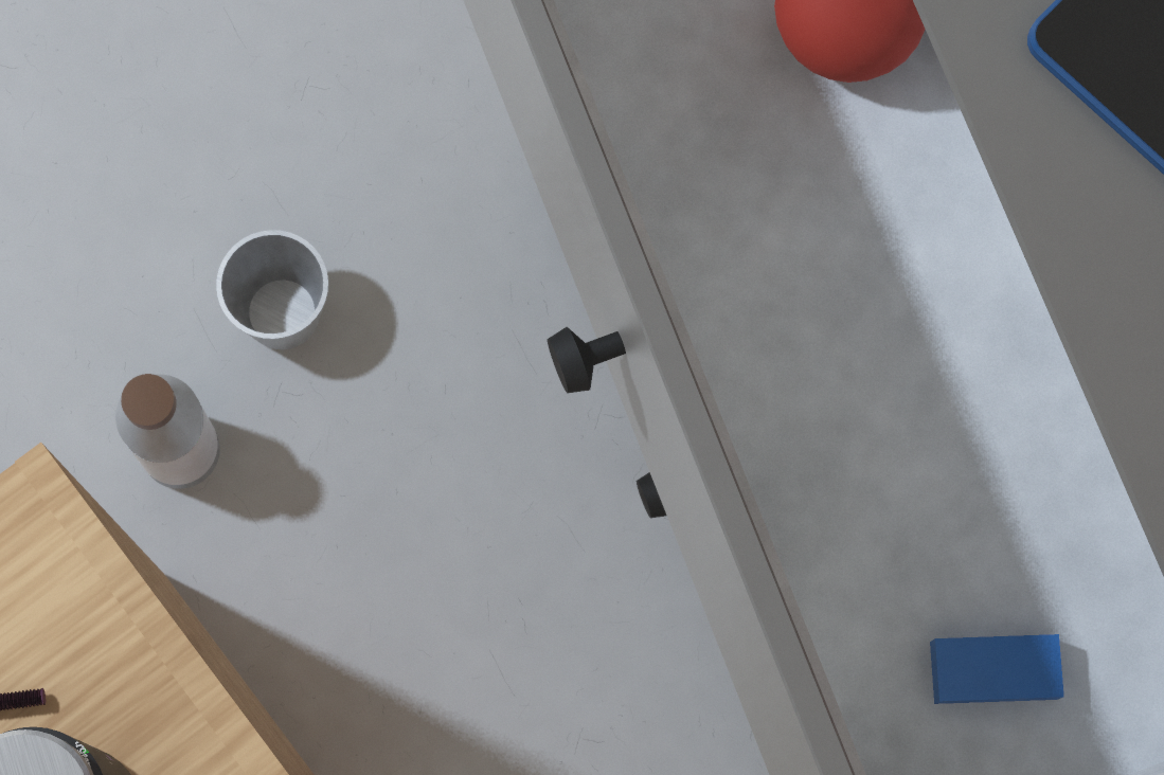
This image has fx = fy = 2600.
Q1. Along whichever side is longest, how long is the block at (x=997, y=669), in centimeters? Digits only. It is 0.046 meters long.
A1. 4.6

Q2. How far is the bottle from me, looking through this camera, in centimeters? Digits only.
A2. 127.4

